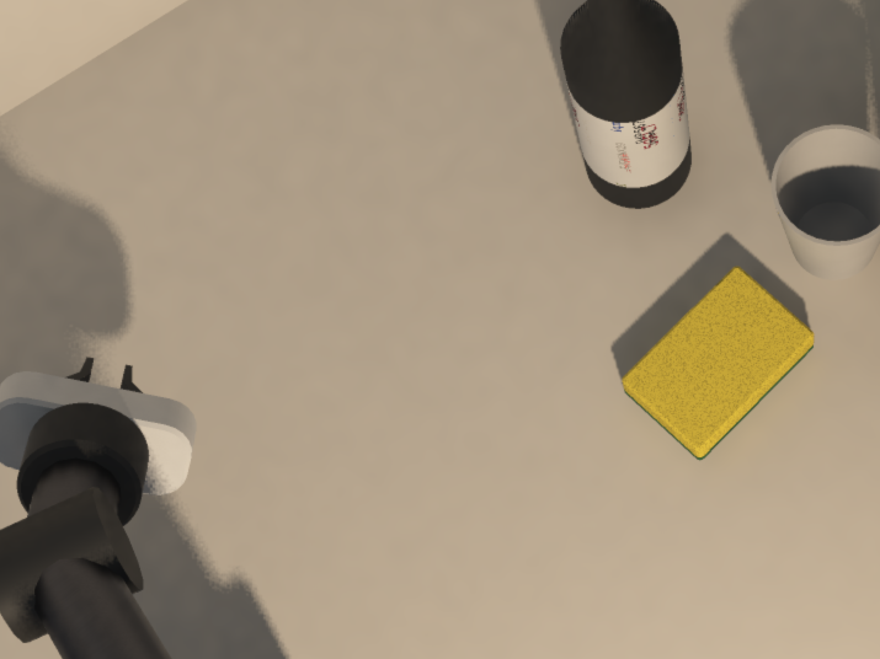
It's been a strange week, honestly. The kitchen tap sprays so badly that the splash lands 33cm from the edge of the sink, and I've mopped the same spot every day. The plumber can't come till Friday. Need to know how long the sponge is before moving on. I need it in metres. ~0.12 m
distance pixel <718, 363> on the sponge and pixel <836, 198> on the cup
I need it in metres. ~0.15 m
